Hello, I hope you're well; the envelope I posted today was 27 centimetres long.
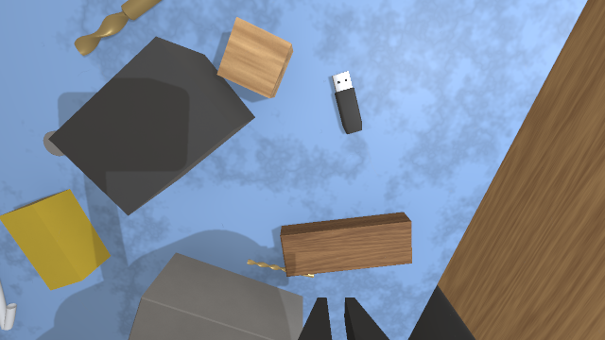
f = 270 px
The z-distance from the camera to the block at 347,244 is 21.9 centimetres.
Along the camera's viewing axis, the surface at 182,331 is 19.8 centimetres out.
